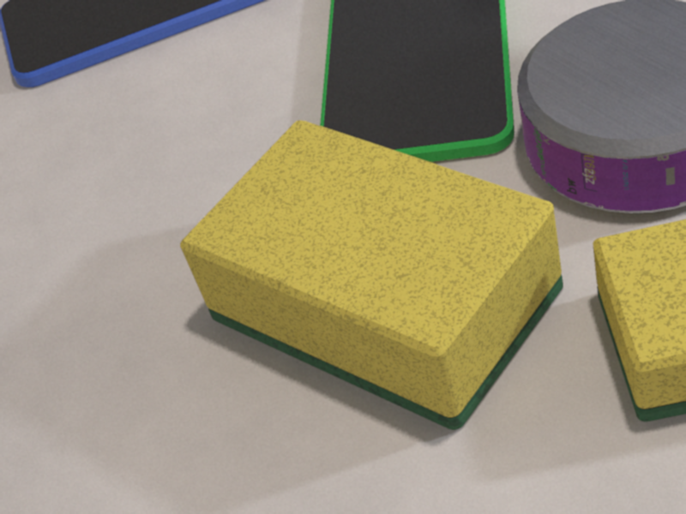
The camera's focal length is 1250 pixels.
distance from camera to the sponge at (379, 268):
0.392 metres
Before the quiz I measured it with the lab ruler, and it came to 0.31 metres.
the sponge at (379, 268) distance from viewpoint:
0.31 metres
